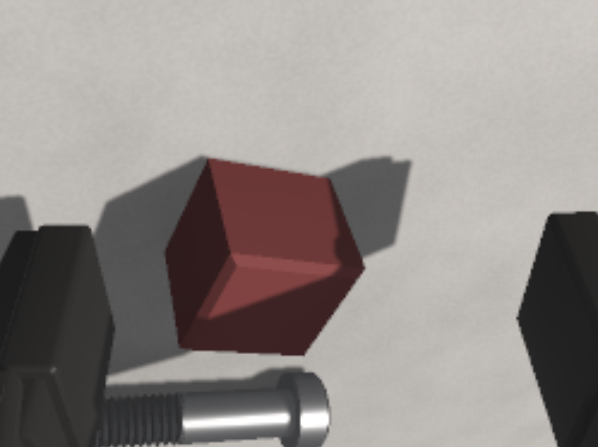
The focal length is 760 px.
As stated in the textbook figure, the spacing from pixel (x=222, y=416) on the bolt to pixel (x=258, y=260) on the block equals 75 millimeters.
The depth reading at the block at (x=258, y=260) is 131 millimeters.
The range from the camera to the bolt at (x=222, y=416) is 193 millimeters.
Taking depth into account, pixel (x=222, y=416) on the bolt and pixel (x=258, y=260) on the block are 75 millimeters apart.
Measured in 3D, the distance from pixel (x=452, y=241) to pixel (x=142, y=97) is 88 millimeters.
